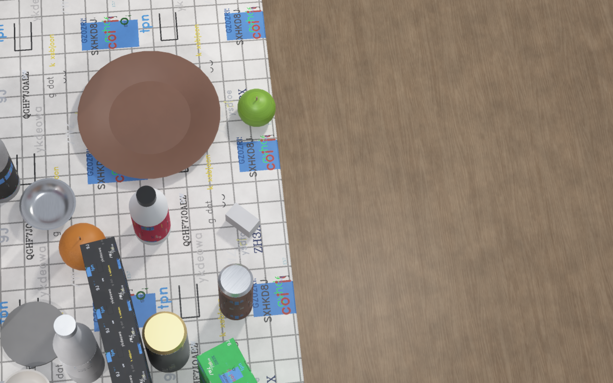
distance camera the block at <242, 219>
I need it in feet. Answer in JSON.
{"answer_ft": 6.2}
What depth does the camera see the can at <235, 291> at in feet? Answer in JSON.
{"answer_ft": 5.6}
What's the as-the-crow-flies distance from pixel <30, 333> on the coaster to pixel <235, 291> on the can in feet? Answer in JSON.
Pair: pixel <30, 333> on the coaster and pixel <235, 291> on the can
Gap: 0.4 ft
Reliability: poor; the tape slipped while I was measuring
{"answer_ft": 1.1}
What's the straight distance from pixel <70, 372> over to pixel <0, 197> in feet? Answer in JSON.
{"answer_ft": 1.1}
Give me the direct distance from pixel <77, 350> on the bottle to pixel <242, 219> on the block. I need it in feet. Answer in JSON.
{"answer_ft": 1.2}
